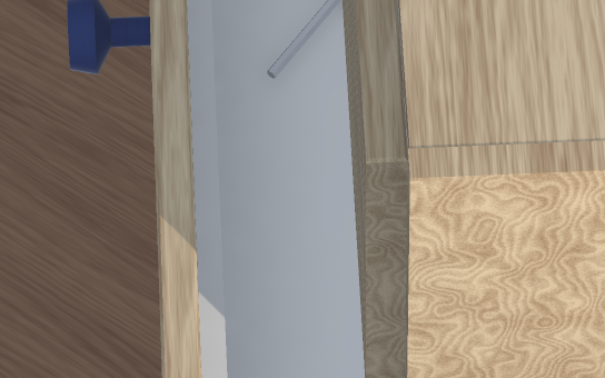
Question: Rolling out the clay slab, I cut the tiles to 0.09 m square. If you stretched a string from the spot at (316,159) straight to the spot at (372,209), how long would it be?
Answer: 0.29 m

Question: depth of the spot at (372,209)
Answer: 1.5 m

